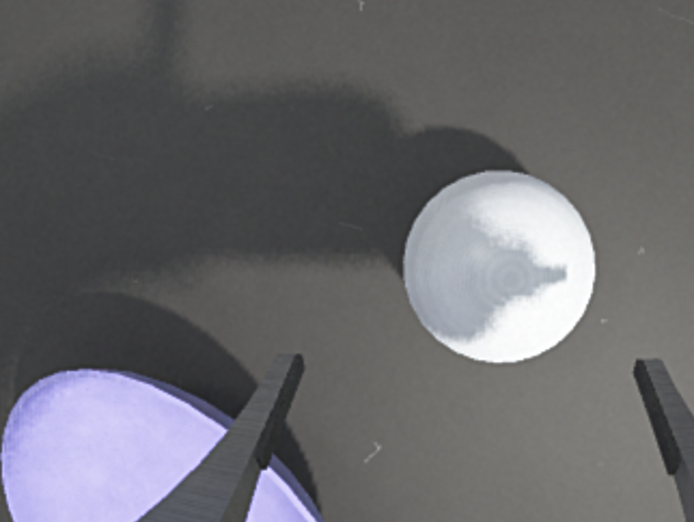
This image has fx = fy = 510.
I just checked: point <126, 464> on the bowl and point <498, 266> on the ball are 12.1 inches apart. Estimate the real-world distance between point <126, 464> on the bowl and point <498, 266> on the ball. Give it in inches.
12.1

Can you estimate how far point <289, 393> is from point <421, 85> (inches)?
7.7

